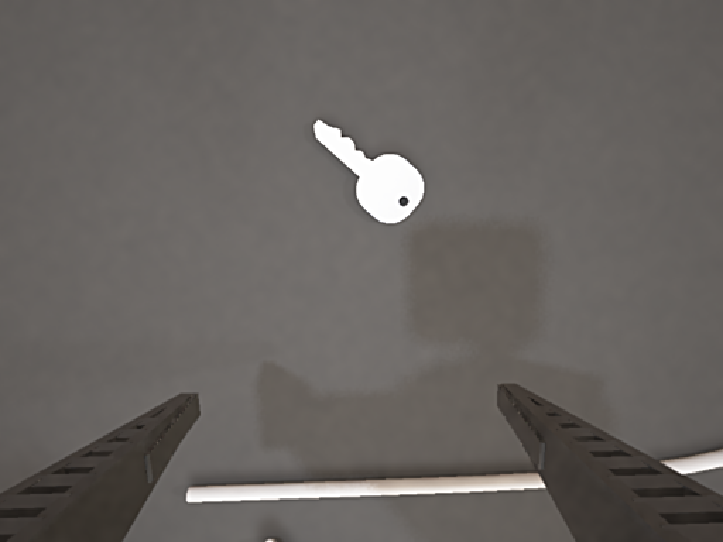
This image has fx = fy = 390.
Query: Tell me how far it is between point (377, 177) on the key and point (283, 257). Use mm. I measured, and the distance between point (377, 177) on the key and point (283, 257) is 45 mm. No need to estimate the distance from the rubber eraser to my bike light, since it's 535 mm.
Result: Using the given value, 45 mm.
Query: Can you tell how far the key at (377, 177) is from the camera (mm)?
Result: Depth: 134 mm.
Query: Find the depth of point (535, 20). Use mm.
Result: It's 128 mm away.
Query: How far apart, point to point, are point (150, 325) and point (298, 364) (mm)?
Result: Straight line: 58 mm.
